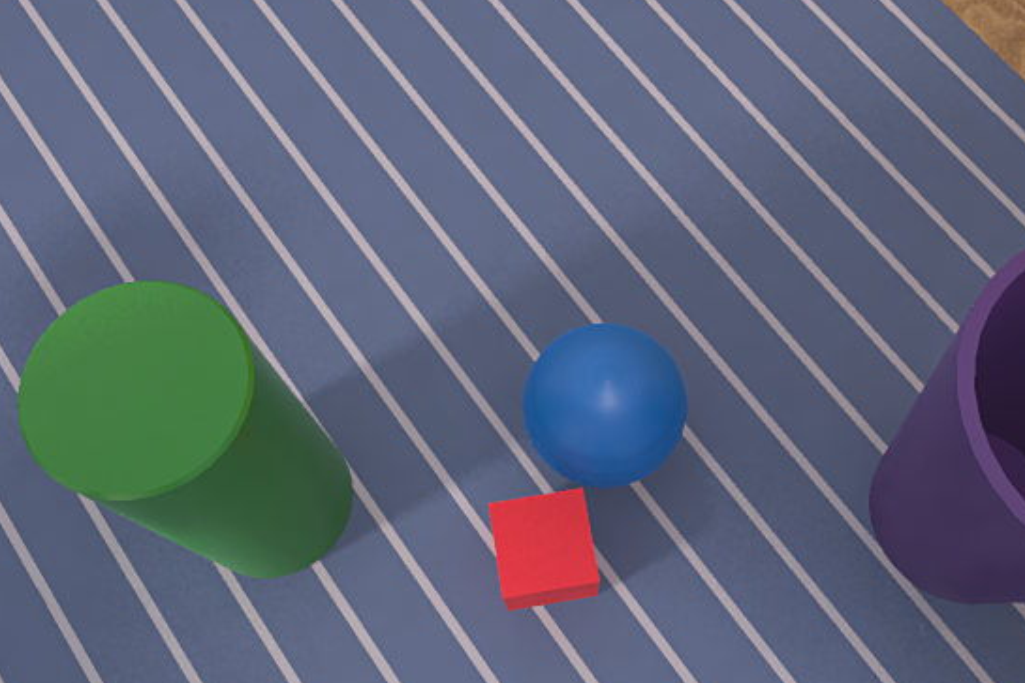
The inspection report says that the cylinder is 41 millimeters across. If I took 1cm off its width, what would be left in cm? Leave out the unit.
3.1
